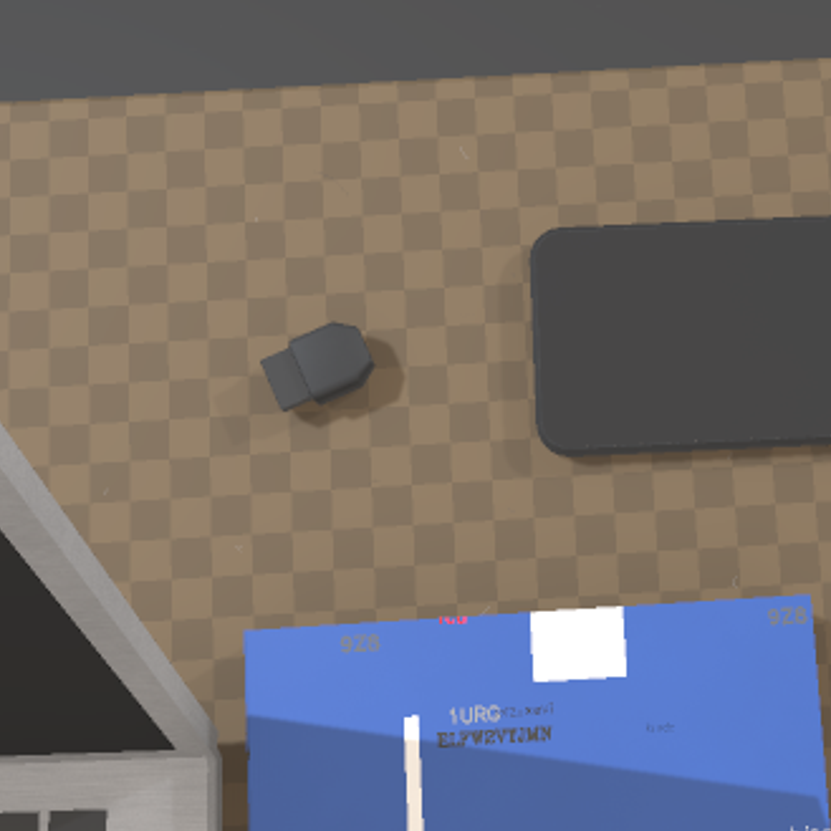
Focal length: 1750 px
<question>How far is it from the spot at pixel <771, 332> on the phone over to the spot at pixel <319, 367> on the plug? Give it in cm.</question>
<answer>around 13.4 centimetres</answer>
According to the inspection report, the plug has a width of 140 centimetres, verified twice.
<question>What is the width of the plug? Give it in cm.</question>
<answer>That 140 centimetres doesn't fit this picture. I'd estimate 2.1 centimetres.</answer>
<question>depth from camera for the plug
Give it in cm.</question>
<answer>around 51.4 centimetres</answer>
